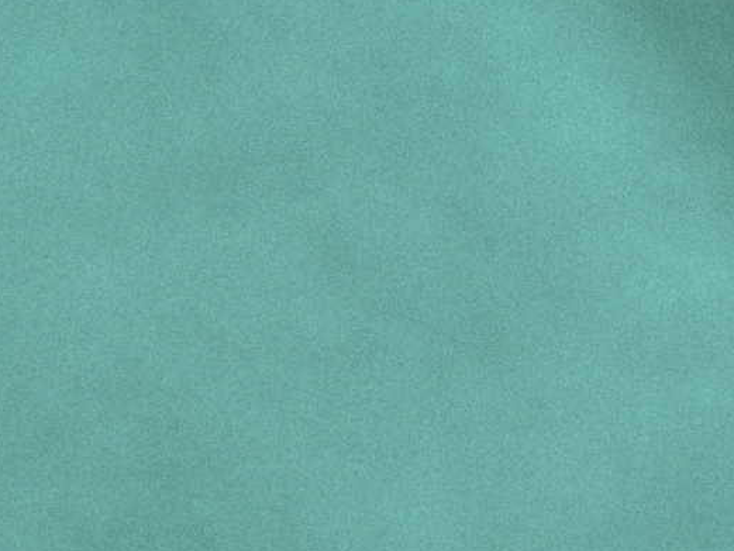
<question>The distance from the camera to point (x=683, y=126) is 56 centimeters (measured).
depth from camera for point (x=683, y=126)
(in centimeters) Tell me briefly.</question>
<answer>56 centimeters, as you mentioned.</answer>
